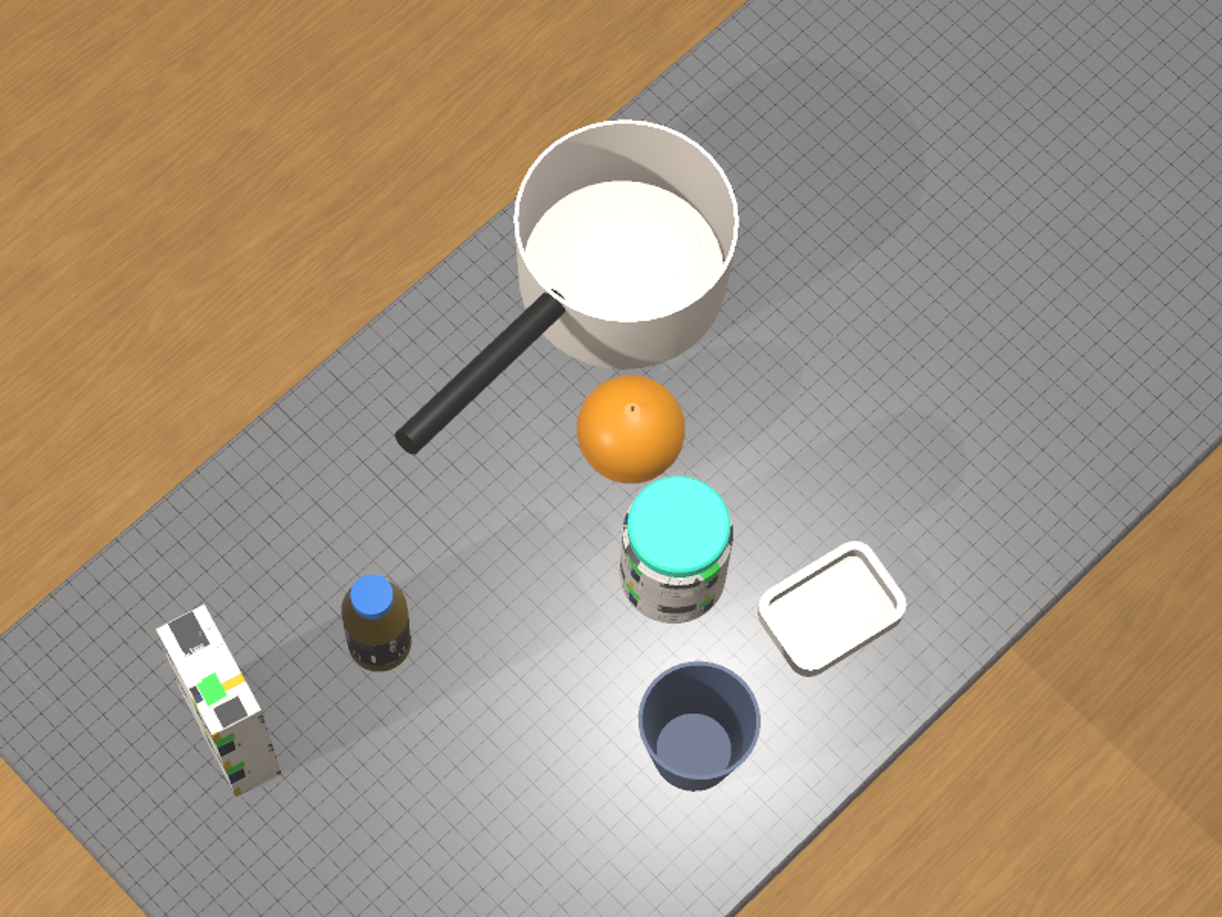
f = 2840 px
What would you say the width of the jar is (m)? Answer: 0.08
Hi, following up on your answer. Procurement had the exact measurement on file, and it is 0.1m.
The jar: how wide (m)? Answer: 0.1
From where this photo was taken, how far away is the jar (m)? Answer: 2.59
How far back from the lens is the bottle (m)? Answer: 2.59
